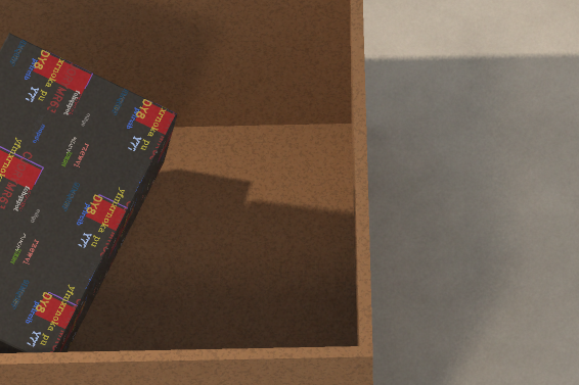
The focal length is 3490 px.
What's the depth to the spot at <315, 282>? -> 6.9 ft
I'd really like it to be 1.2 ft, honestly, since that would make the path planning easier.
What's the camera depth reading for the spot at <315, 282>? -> 6.9 ft
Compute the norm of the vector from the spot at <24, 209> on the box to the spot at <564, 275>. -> 1.2 ft
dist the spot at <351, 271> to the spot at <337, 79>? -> 0.4 ft
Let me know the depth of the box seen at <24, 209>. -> 6.2 ft
